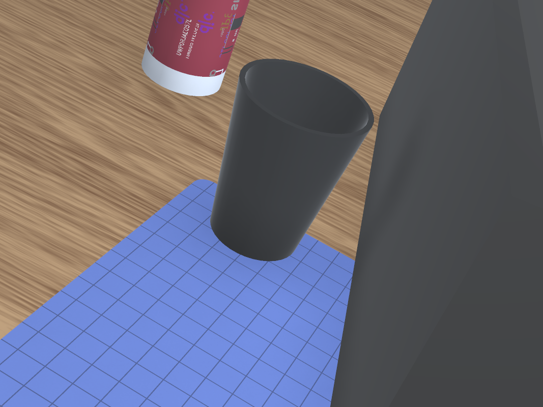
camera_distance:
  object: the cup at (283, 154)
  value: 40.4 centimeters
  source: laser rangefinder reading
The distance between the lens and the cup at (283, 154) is 40.4 centimeters.
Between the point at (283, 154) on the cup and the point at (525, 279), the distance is 17.4 centimeters.
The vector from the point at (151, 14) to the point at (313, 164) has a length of 27.5 centimeters.
